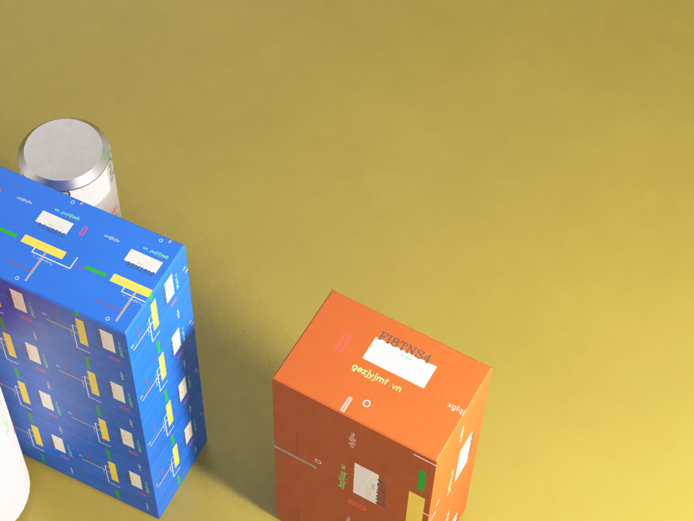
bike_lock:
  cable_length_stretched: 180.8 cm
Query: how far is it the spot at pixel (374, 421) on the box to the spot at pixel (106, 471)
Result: 20.3 cm
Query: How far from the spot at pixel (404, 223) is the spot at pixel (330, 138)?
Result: 8.6 cm
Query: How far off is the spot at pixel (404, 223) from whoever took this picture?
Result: 105.4 cm
